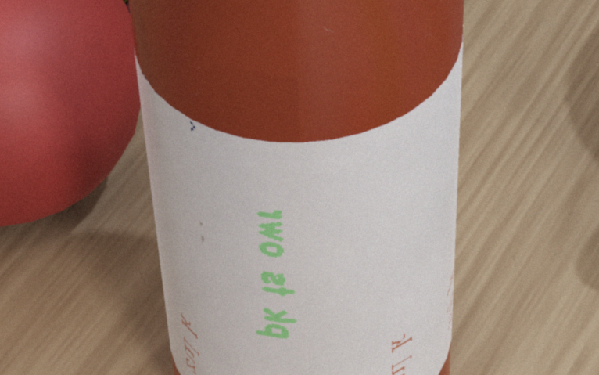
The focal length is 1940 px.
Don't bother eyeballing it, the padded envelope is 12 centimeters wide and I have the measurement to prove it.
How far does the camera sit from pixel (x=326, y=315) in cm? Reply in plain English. The camera sees pixel (x=326, y=315) at a depth of 41.5 centimeters.
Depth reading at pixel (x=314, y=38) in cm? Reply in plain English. The depth at pixel (x=314, y=38) is 36.4 centimeters.
